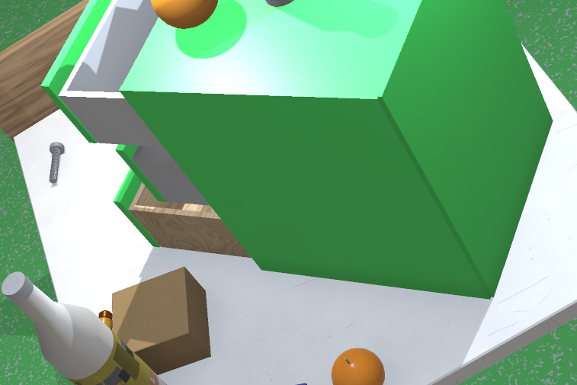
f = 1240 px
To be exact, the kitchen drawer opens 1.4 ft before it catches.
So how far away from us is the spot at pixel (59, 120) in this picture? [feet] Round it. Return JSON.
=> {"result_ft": 6}
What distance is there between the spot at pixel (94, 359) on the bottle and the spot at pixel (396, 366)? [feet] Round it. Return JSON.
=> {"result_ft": 1}
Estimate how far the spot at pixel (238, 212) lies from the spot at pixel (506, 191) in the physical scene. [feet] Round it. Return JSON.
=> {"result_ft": 1}
